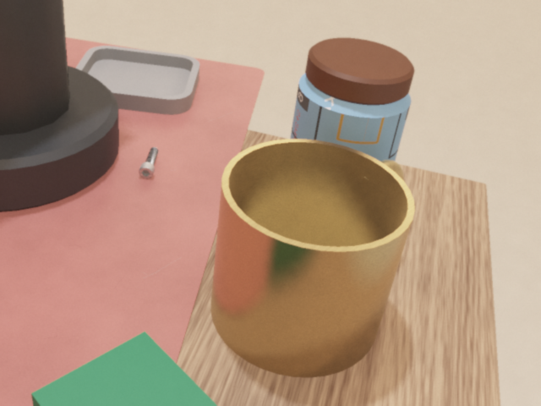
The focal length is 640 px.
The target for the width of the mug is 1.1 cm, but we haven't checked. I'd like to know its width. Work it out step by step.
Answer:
Depth ≈ 28.7 cm
Endpoints: (218, 231), (391, 284)
Size in the image = sqrt((391 - 218)^2 + (284 - 231)^2) = 181 px
Actual size = depth * size in the image / focal length = 28.7 * 181 / 640 = 8.1 cm
